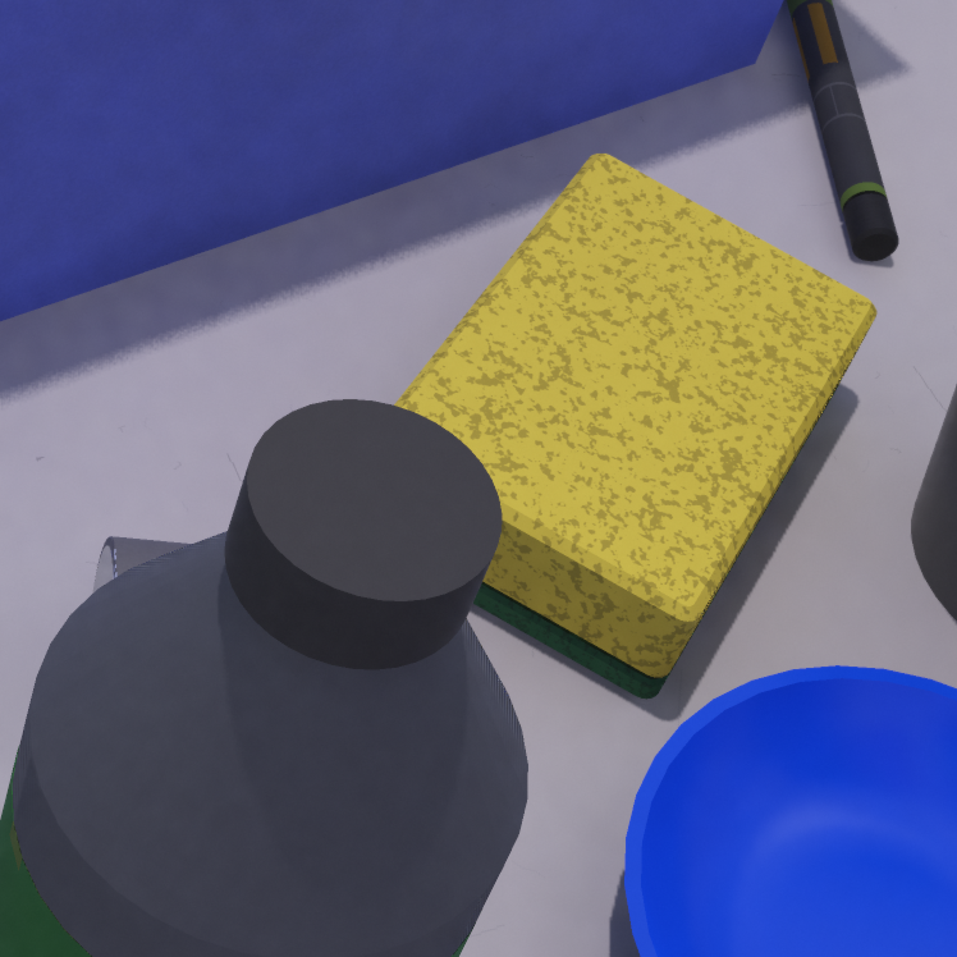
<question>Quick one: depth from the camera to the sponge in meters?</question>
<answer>0.516 m</answer>
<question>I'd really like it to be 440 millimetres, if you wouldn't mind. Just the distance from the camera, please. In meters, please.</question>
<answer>0.516 m</answer>
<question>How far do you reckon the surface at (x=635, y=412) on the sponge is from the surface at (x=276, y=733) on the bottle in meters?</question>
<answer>0.218 m</answer>
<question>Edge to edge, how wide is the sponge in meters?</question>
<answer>0.071 m</answer>
